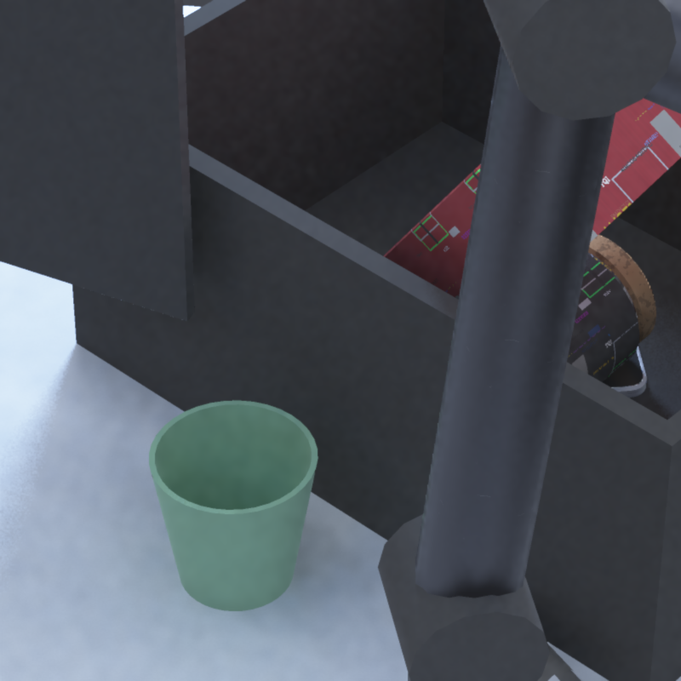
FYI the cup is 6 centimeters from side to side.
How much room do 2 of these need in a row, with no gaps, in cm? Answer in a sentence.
It works out to 12 centimeters.

